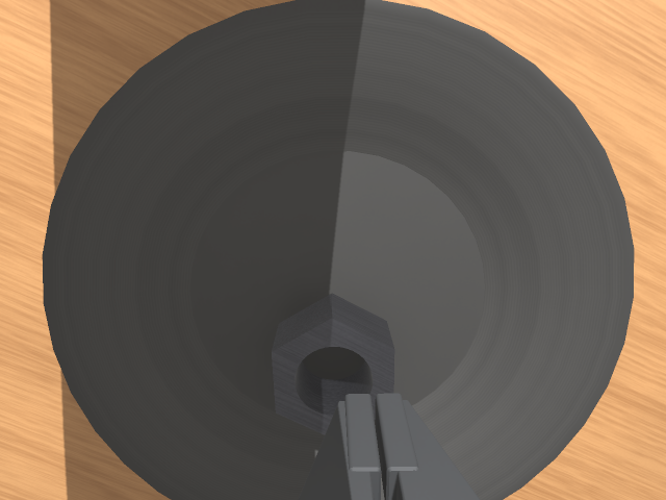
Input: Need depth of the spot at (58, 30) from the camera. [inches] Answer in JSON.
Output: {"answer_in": 5.2}
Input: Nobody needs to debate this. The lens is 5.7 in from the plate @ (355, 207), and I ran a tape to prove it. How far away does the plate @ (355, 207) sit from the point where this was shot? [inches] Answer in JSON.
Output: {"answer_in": 5.7}
